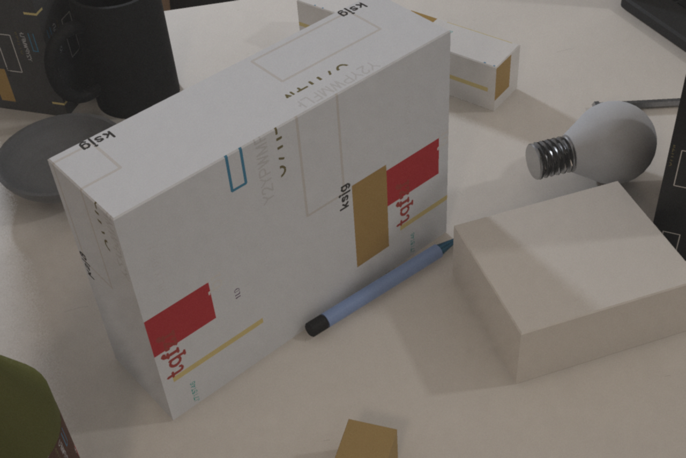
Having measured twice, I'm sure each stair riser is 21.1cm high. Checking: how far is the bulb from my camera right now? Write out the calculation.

Physical size ≈ 8.0 cm
Edge pixels: (534, 142), (656, 142)
Size in the image = 656 - 534 = 122 px
Focal length ≈ 970 px
Distance = focal length · physical size / size in the image = 970 · 8.0 / 122 = 63.6 cm
